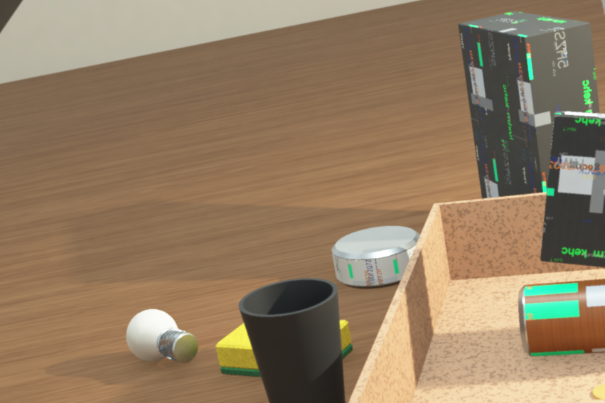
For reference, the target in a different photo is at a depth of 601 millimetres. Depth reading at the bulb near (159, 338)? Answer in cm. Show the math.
Actual span ≈ 4.2 cm
Edges: (161, 359), (163, 312)
Span in the image = sqrt((163 - 161)^2 + (359 - 312)^2) = 47 px
Focal length ≈ 1130 px
Distance = focal length * actual span / span in the image = 1130 * 4.2 / 47 = 101.0 cm
